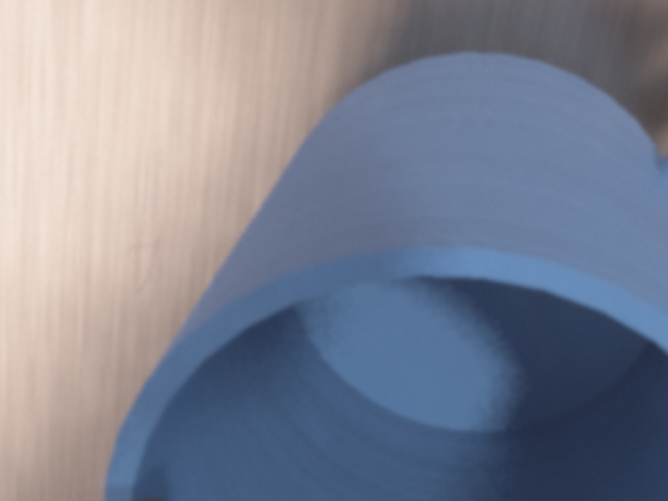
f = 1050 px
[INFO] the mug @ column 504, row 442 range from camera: 19.5 cm.
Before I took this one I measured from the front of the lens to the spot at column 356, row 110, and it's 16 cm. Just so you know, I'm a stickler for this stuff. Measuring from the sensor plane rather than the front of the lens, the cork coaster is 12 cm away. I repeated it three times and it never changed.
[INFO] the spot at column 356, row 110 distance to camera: 16 cm.
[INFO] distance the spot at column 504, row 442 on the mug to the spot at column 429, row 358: 2.1 cm.
